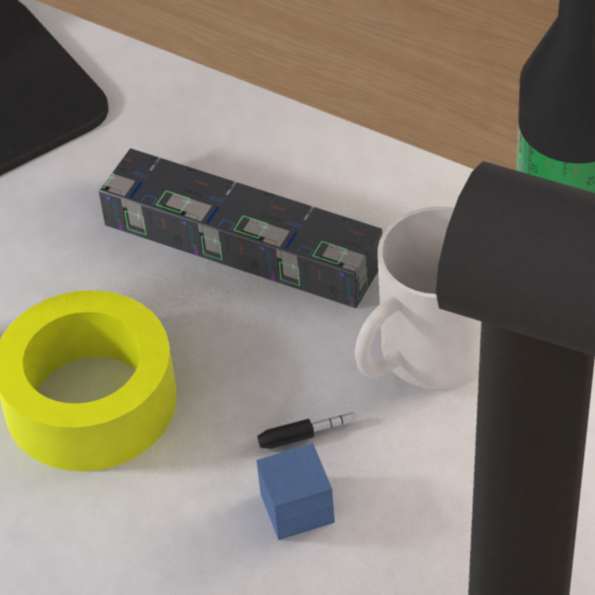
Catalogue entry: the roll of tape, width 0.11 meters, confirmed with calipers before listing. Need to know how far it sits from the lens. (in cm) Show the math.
Real size ≈ 11.0 cm (your figure)
Edges: (0, 398), (172, 363)
Apparent size = sqrt((172 - 0)^2 + (398 - 363)^2) = 176 px
Focal length ≈ 2110 px
Distance from the camera = focal length * real size / apparent size = 2110 * 11.0 / 176 = 131.9 cm
